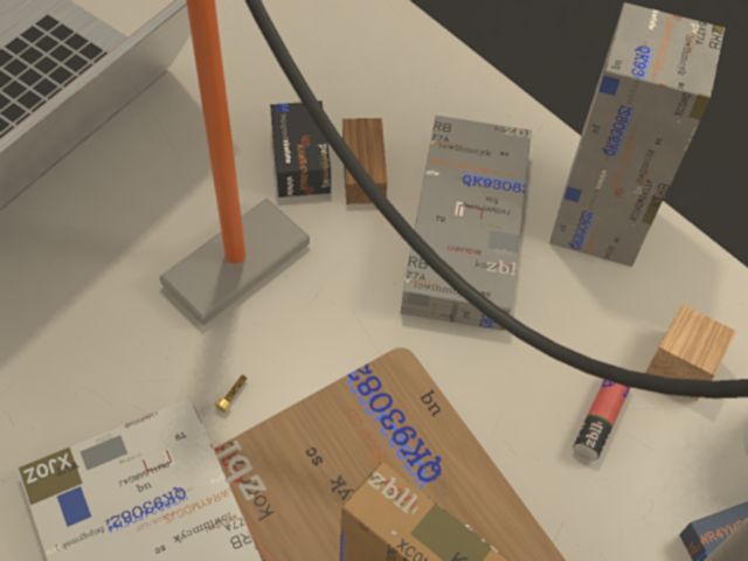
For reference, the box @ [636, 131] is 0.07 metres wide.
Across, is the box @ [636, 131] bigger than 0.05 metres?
Yep

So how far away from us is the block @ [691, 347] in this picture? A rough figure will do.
The camera is 0.75 metres from the block @ [691, 347].

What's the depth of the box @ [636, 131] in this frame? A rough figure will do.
That's 0.71 metres.

